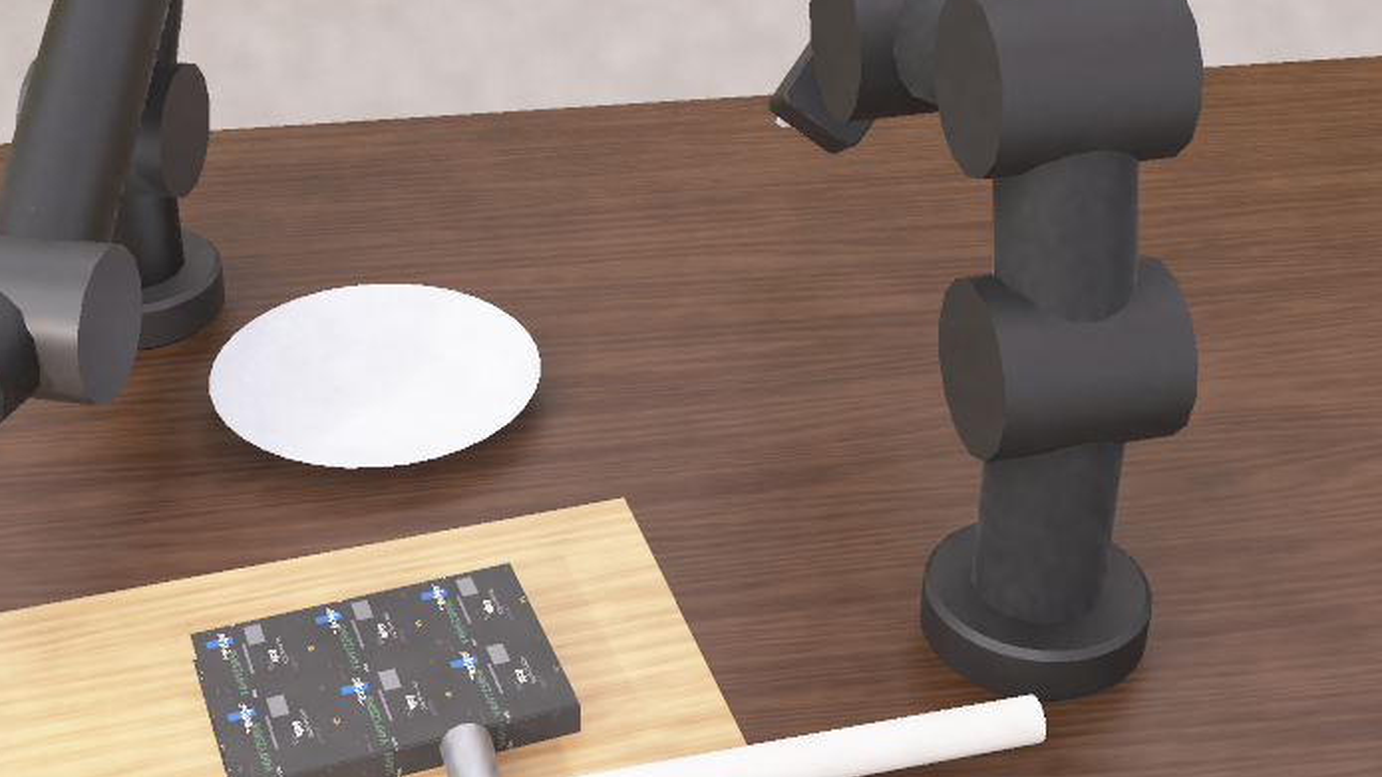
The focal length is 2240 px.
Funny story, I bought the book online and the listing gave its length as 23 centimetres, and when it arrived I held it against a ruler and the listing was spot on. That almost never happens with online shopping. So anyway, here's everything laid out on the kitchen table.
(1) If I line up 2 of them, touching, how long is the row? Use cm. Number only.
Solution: 46
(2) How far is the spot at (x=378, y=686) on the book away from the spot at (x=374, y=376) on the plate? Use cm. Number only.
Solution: 40.3
